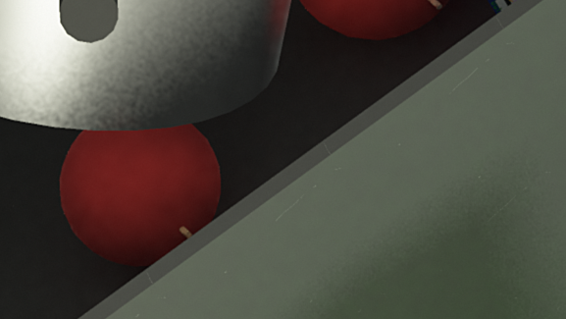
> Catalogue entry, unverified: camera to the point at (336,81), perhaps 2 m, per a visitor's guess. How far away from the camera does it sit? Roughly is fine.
Roughly 1.9 m
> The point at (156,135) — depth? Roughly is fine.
Roughly 1.8 m
